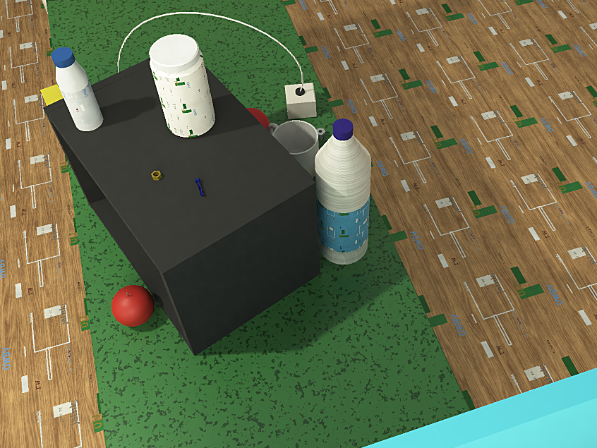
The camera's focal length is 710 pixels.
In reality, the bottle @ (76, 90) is 4 cm wide.
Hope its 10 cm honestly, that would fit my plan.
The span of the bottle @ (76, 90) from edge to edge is 4 cm.
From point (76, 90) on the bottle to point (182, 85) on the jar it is 17 cm.
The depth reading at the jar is 102 cm.
